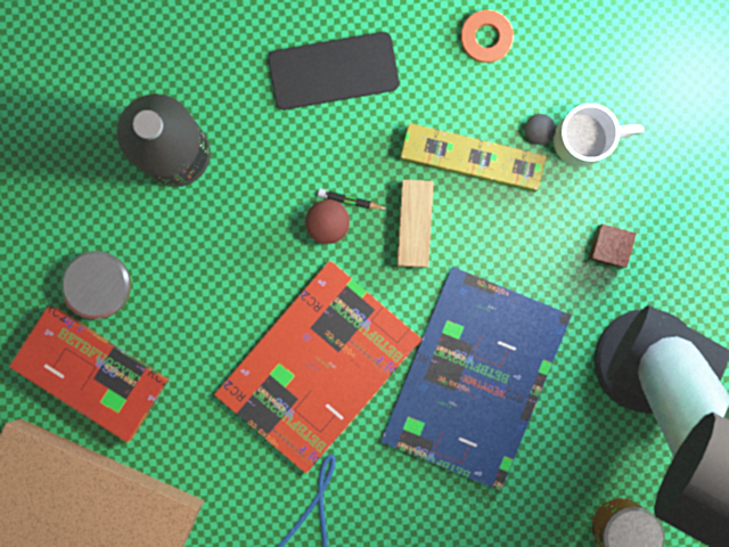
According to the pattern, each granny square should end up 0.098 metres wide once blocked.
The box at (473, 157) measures 0.05 metres across.
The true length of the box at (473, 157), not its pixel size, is 0.18 metres.
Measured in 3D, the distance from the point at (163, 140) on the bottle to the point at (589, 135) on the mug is 0.58 metres.
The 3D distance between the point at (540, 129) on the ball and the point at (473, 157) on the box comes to 0.09 metres.
